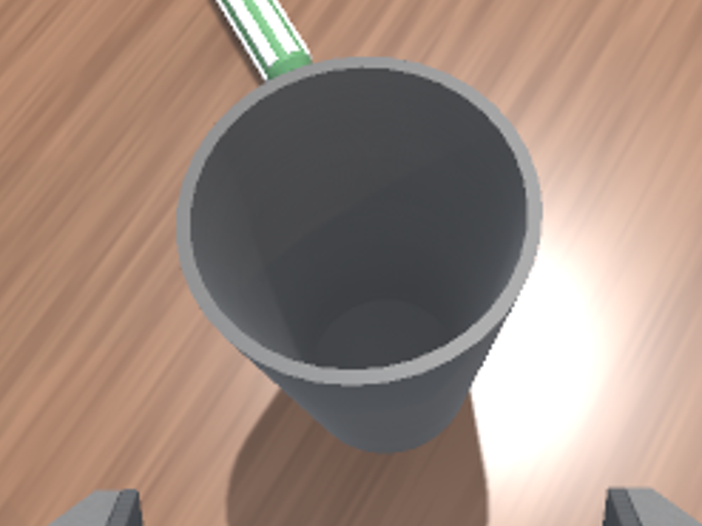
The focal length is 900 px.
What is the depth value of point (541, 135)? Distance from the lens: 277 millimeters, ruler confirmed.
277 millimeters

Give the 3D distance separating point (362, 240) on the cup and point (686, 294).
about 96 millimeters

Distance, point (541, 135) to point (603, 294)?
about 55 millimeters

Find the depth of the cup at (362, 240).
about 227 millimeters

